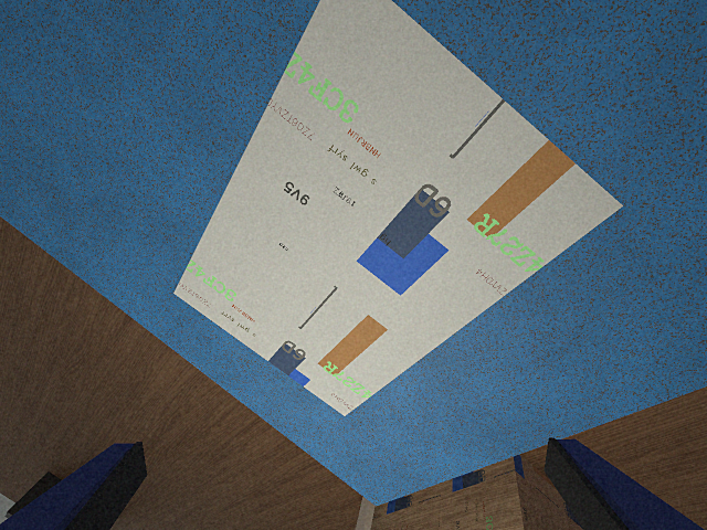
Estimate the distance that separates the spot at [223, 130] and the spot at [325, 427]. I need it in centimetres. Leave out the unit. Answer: 30.6
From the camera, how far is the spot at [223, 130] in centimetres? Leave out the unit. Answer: 24.8
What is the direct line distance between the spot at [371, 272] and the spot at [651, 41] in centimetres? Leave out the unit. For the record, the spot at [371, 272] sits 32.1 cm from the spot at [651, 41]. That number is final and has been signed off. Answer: 32.1
